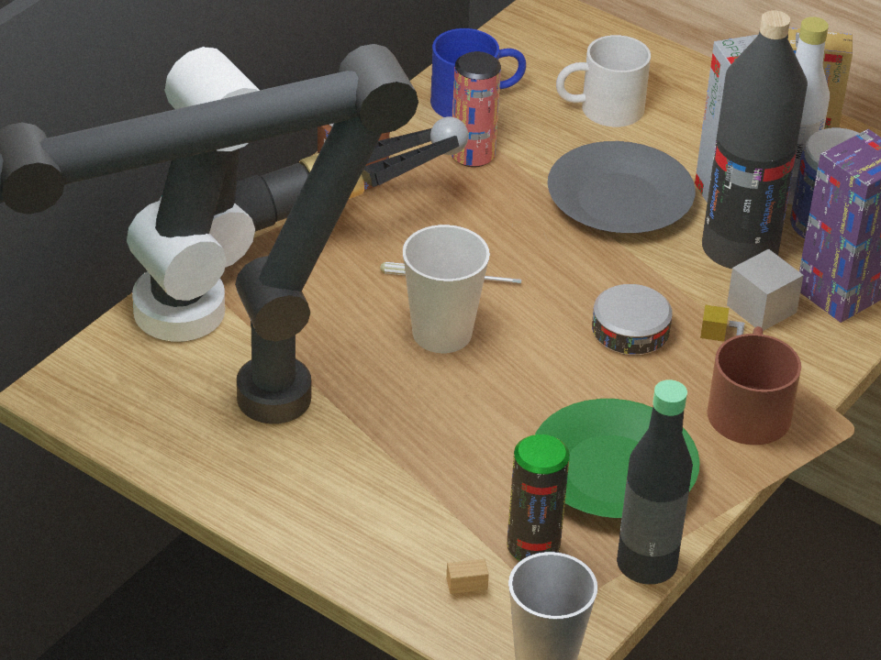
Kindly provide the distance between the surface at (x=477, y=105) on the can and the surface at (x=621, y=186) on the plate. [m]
0.2

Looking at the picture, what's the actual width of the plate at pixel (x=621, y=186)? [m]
0.17

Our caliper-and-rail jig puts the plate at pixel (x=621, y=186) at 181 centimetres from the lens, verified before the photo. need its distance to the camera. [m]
1.81

